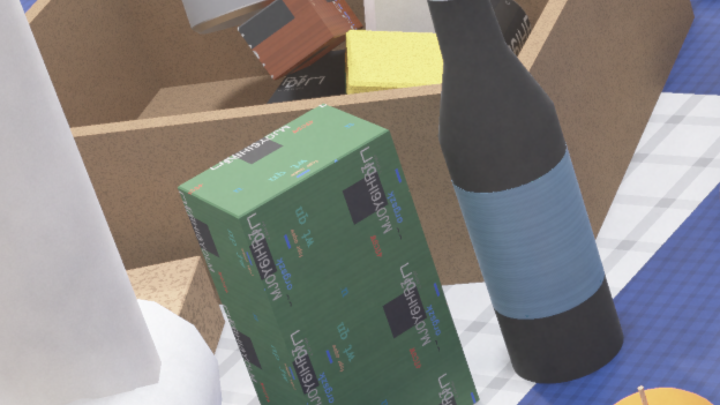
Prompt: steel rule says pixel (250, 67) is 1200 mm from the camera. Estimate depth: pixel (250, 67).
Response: The depth is 1200 mm.

